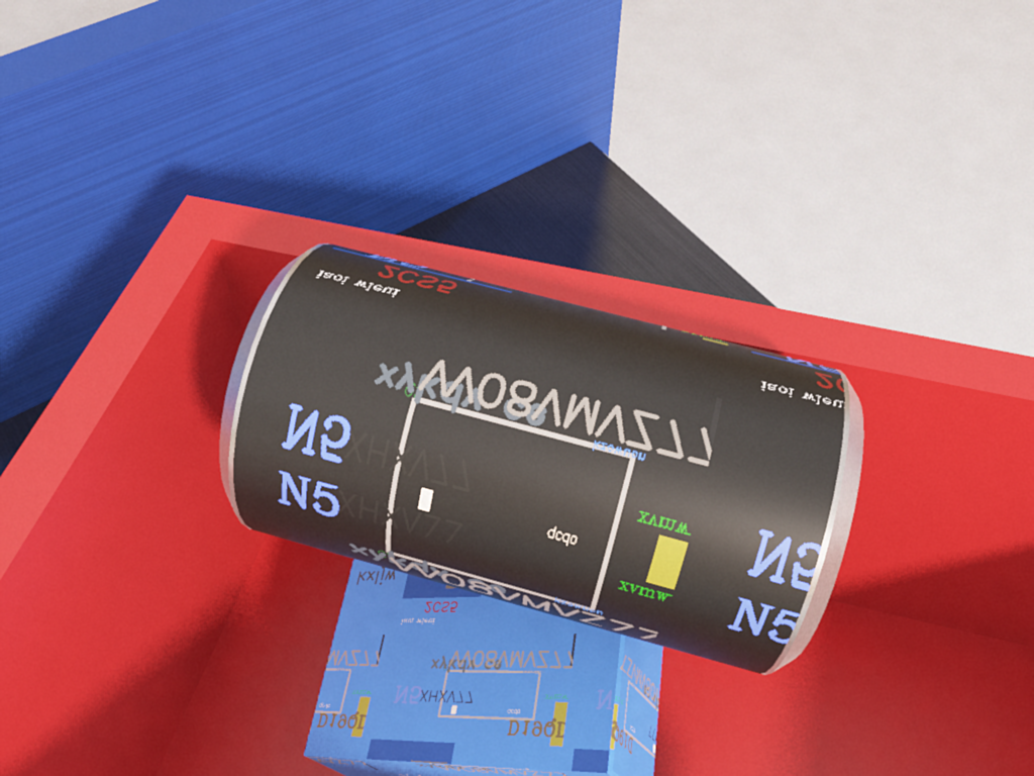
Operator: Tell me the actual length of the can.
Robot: 121 mm
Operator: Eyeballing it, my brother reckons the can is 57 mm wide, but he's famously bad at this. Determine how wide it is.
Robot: 63 mm
